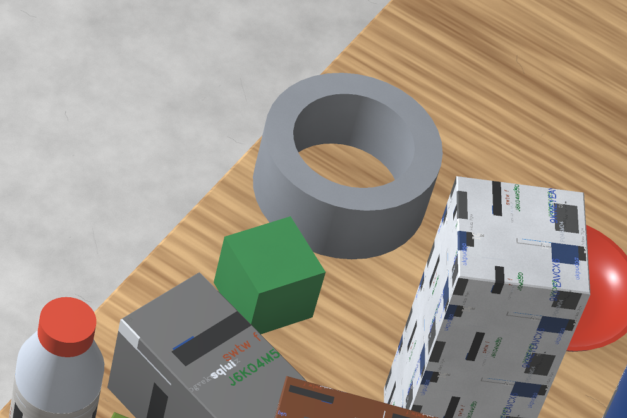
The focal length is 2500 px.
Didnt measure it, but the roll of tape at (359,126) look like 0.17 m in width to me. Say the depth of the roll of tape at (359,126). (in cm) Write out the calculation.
Real size ≈ 10.9 cm
Edge pixels: (261, 137), (431, 194)
Apparent size = √((431 − 261)² + (194 − 137)²) = 179 px
Depth = focal length × real size / apparent size = 2500 × 10.9 / 179 = 152.2 cm
